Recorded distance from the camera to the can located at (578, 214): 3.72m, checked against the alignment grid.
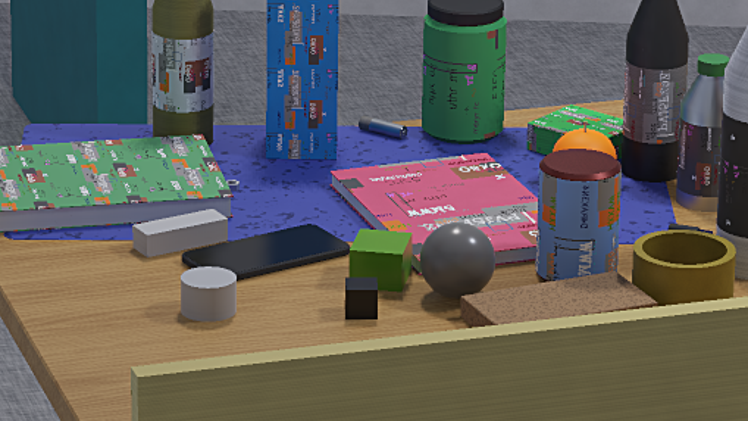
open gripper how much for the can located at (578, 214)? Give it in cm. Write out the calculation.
Depth = 372.0 cm (as stated)
Endpoints: (538, 214), (619, 217)
Apparent size = sqrt((619 - 538)^2 + (217 - 214)^2) = 81 px
Focal length ≈ 3740 px
Real size = depth * apparent size / focal length = 372.0 * 81 / 3740 = 8.1 cm
